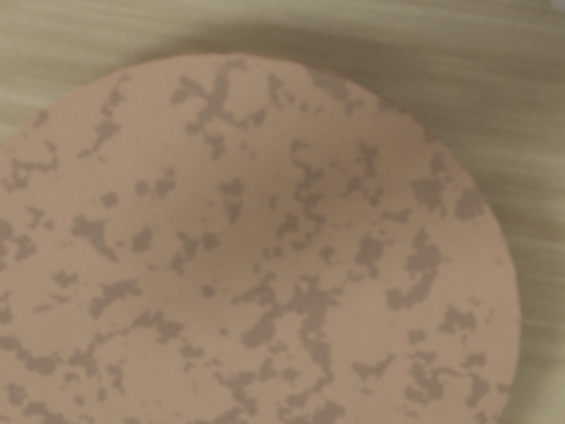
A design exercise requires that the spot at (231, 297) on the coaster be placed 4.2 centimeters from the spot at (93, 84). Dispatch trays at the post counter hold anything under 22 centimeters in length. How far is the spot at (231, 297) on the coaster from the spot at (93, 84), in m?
The Euclidean distance from the spot at (231, 297) on the coaster to the spot at (93, 84) measures 0.036m.
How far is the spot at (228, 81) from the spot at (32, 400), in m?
The Euclidean distance from the spot at (228, 81) to the spot at (32, 400) measures 0.06m.
